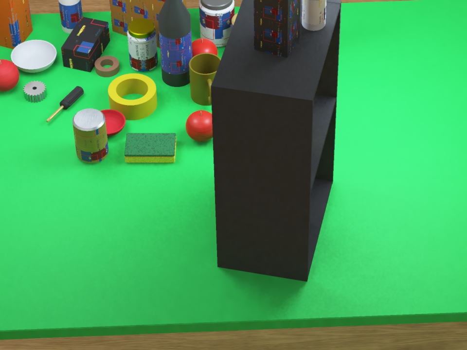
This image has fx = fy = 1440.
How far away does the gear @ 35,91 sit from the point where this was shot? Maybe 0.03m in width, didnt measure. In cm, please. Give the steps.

Real size: about 5.3 cm
Endpoints: (24, 93), (46, 89)
Size in pixels = sqrt((46 - 24)^2 + (93 - 89)^2) = 22 px
Distance from the camera = focal length * real size / size in pixels = 1440 * 5.3 / 22 = 346.9 cm
